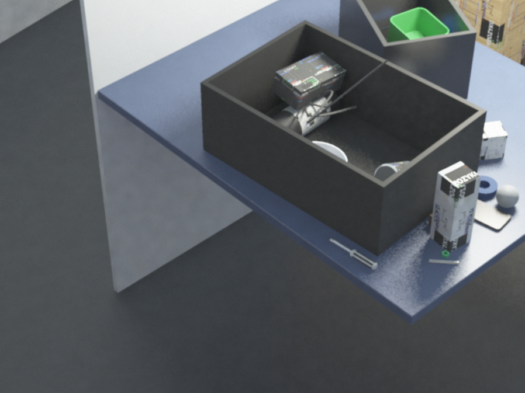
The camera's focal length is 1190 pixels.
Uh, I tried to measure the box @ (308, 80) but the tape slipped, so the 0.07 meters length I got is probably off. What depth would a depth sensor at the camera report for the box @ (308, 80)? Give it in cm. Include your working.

Physical size ~ 19.0 cm
Edge pixels: (277, 95), (338, 65)
Size in the image = sqrt((338 - 277)**2 + (95 - 65)**2) = 68 px
Depth = focal length * physical size / size in the image = 1190 * 19.0 / 68 = 332.5 cm
